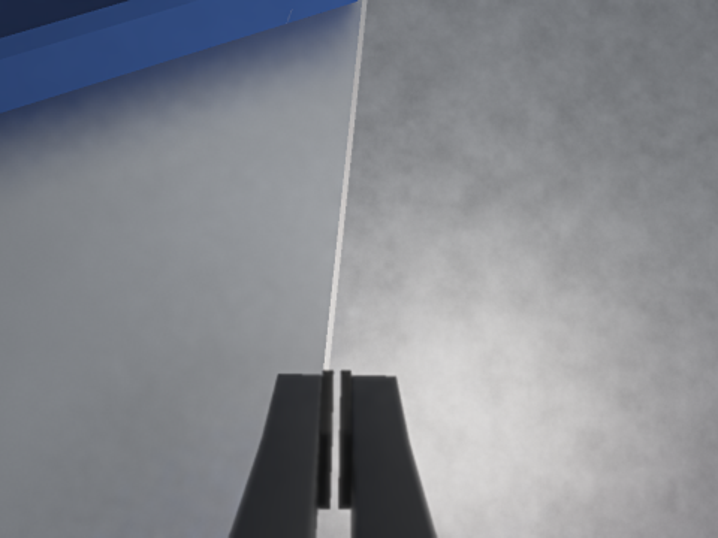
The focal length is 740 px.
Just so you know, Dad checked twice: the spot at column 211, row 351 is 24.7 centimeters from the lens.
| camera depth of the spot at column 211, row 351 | 24.7 centimeters |
